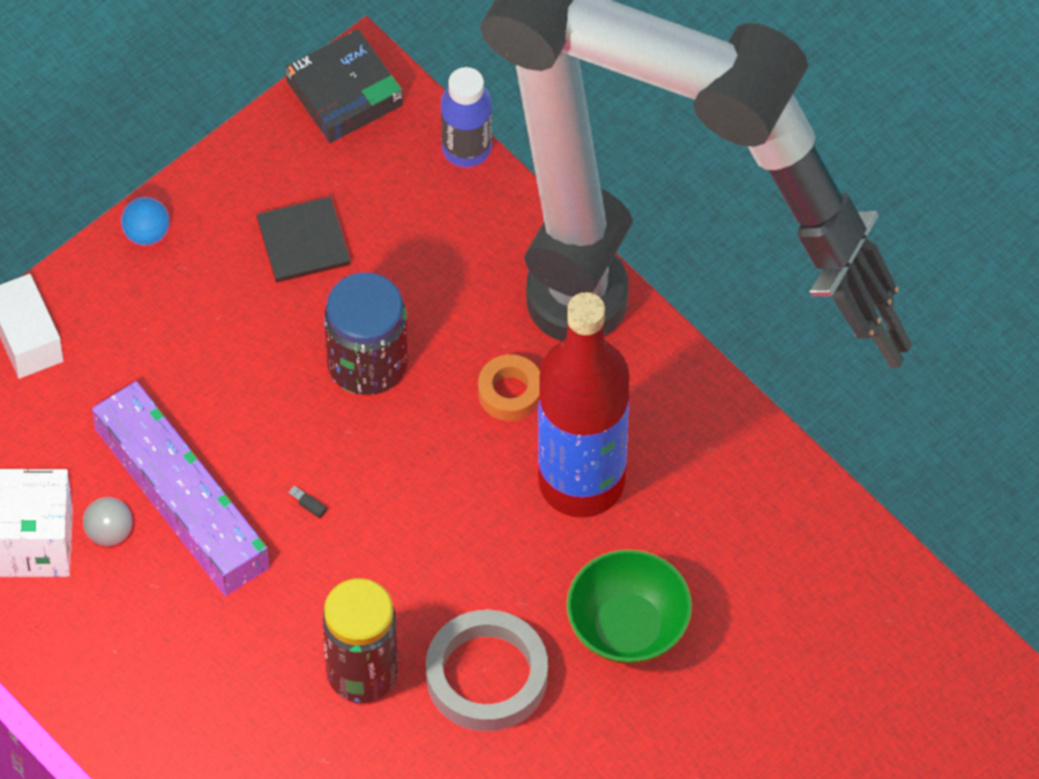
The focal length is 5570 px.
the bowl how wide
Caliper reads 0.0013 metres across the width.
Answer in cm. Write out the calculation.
0.0013 metres can't be right, so I'll go by the picture.
Depth ≈ 476.7 cm
Opposite edges: (574, 579), (682, 633)
Size in the image = √((682 - 574)² + (633 - 579)²) = 121 px
Physical size = depth × size in the image / focal length = 476.7 × 121 / 5570 = 10.4 cm
